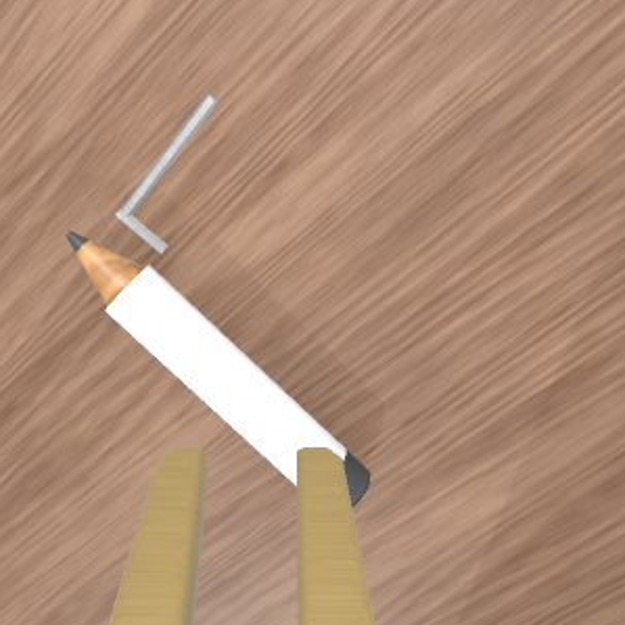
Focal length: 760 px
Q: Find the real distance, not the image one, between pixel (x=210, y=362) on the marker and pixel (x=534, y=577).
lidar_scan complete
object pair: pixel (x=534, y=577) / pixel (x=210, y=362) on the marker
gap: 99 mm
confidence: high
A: 99 mm.
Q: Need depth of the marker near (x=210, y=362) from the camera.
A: ~169 mm.
